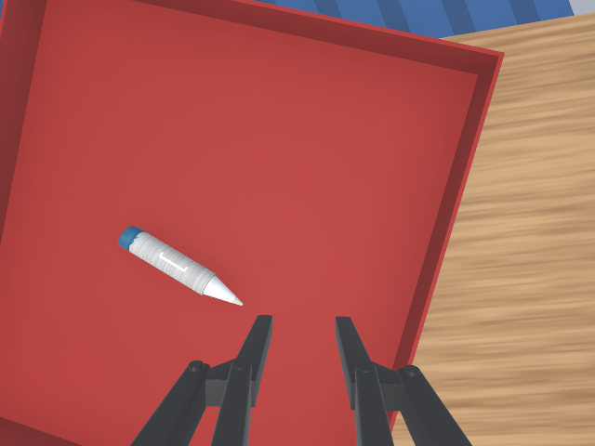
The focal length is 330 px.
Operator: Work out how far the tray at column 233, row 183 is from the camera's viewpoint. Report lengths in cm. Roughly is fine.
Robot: 21 centimetres
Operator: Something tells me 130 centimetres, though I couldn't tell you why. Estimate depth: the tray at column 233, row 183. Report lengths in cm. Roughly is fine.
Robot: 21 centimetres
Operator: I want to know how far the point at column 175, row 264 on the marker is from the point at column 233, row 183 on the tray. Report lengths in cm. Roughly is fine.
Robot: 6 centimetres
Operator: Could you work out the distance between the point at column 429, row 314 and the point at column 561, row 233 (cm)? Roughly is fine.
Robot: 9 centimetres
